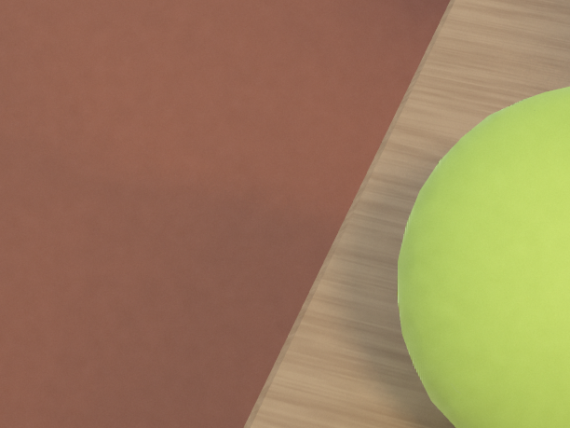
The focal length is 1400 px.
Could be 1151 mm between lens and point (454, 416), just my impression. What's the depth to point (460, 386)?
241 mm
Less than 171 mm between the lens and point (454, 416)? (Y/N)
N
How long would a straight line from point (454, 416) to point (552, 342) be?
31 mm
